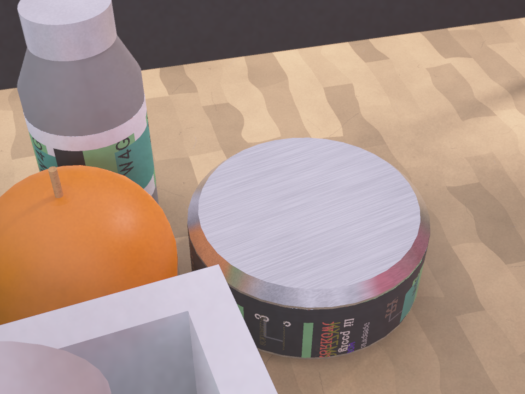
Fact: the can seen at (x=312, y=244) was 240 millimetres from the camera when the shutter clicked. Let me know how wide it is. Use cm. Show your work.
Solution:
Distance ~ 24.0 cm (from the question)
Endpoints: (190, 248), (426, 248)
Span in the image = 426 - 190 = 236 px
Focal length ~ 700 px
Physical span = distance * span in the image / focal length = 24.0 * 236 / 700 = 8.1 cm
